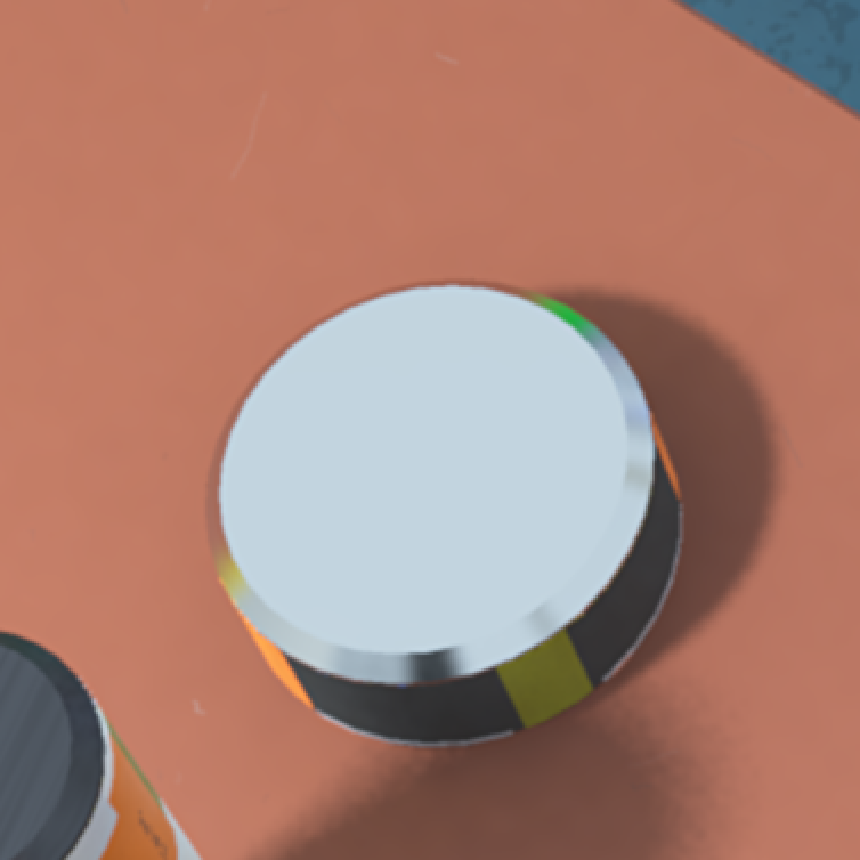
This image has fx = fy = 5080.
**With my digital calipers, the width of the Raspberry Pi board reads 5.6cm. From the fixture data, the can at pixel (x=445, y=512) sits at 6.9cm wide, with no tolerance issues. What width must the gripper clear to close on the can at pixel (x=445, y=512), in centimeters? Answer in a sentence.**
The stated value is 6.9cm.

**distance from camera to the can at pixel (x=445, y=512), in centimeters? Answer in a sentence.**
The camera is 76.4cm from the can at pixel (x=445, y=512).

